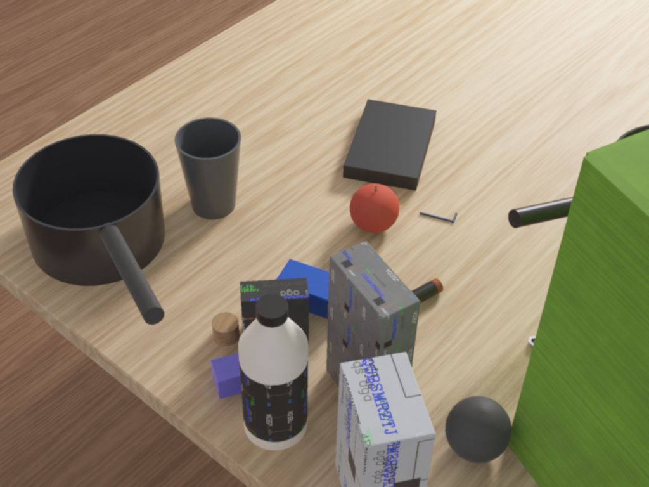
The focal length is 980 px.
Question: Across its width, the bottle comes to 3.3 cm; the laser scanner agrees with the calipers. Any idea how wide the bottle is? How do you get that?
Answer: Physical span = 3.3 cm (from the question)
There's nothing to calculate: the width is 3.3 cm.
